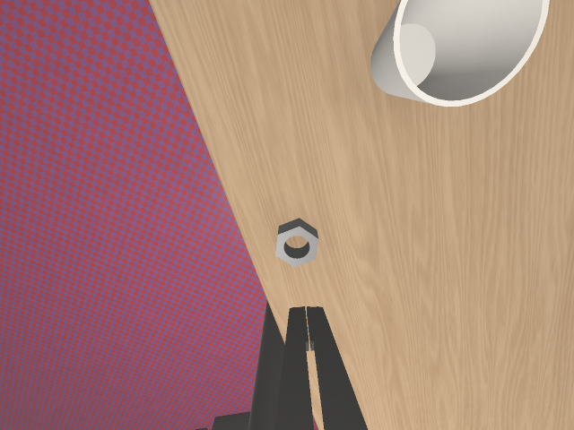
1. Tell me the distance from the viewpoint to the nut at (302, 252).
It's 24.7 centimeters away.
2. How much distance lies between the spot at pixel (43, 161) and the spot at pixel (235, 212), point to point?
approx 115.7 centimeters
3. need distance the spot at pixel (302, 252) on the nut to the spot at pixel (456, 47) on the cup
That's roughly 19.7 centimeters.
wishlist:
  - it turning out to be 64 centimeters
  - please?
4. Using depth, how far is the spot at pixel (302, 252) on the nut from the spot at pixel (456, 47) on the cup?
~19.7 centimeters
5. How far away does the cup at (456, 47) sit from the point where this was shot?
The camera is 16.9 centimeters from the cup at (456, 47).
